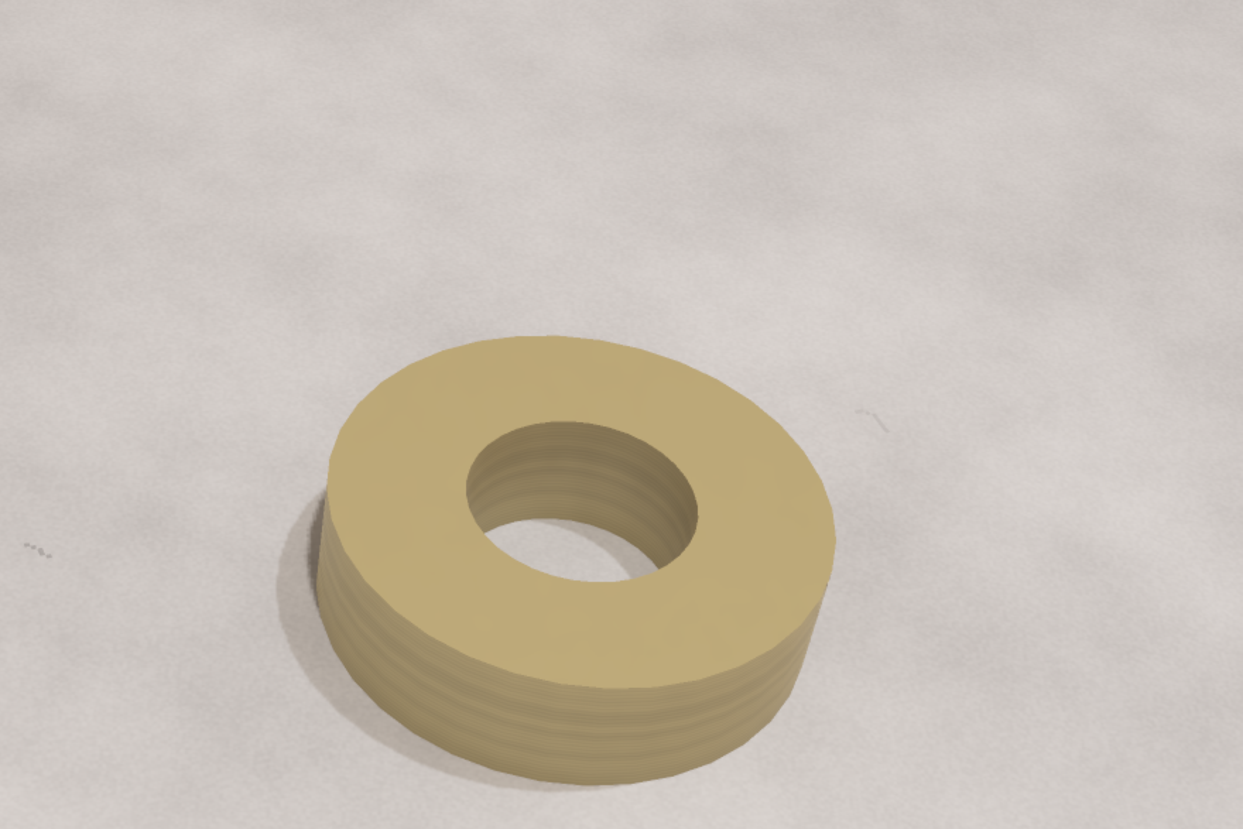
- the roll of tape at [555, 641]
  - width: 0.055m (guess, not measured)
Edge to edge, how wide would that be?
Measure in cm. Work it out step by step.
Distance ≈ 32.5 cm
Endpoints: (322, 534), (825, 587)
Size in the image = √((825 − 322)² + (587 − 534)²) = 506 px
Focal length ≈ 2440 px
Physical size = distance × size in the image ÷ focal length = 32.5 × 506 ÷ 2440 = 6.7 cm
